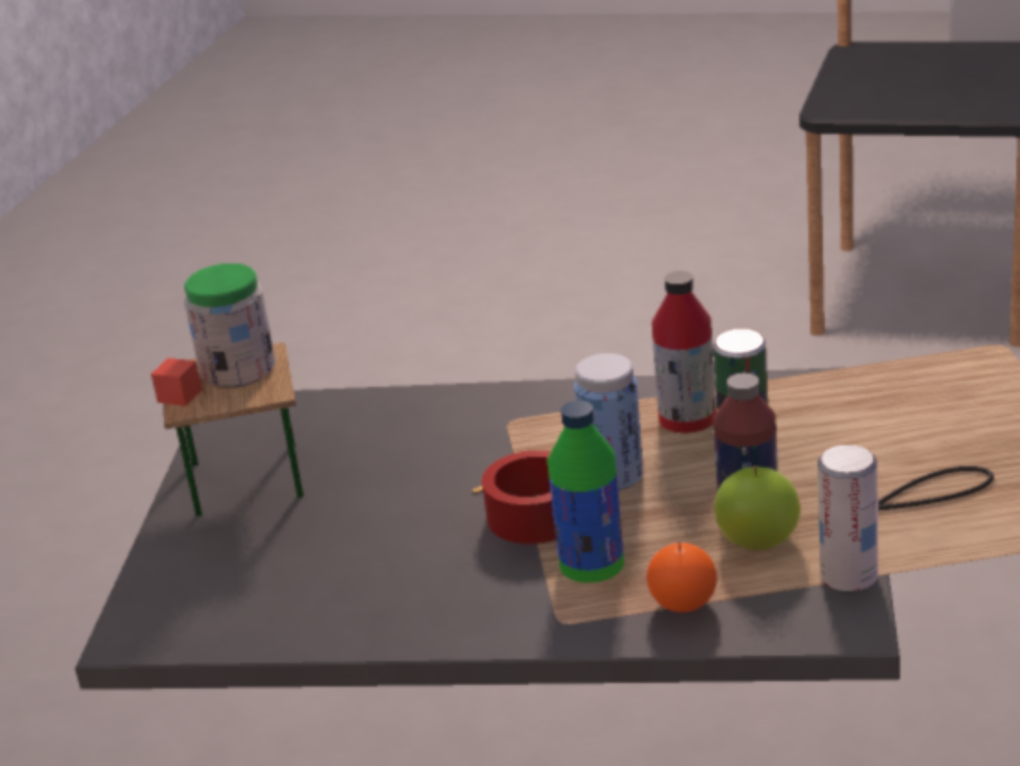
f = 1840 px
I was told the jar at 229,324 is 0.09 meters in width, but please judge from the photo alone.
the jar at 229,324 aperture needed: 0.08 meters
